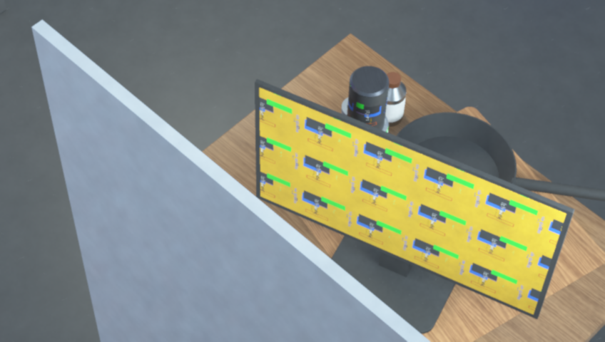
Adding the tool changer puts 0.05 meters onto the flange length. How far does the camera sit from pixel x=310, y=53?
3.55 meters
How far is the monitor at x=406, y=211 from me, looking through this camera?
2.26 meters
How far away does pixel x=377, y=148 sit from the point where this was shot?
2.16 meters
